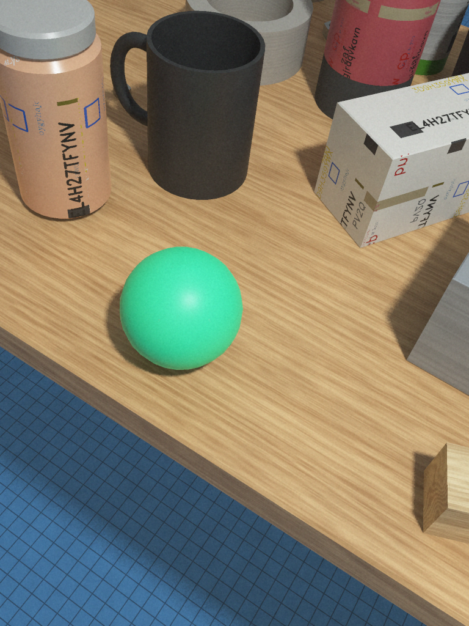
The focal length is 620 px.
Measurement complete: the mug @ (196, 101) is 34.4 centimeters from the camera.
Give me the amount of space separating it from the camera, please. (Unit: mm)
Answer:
344 mm.
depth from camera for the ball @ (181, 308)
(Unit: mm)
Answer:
Roughly 276 mm.
